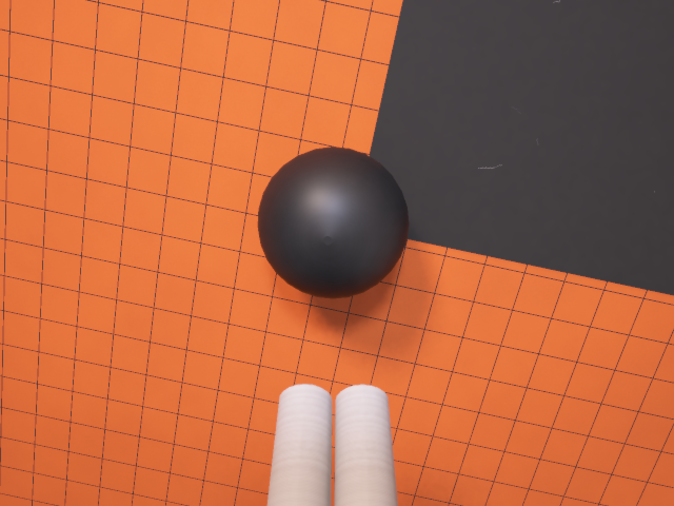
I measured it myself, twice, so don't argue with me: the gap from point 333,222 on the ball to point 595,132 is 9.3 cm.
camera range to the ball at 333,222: 11.6 cm.
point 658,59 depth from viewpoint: 14.2 cm.
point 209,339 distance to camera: 17.3 cm.
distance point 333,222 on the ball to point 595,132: 9.3 cm.
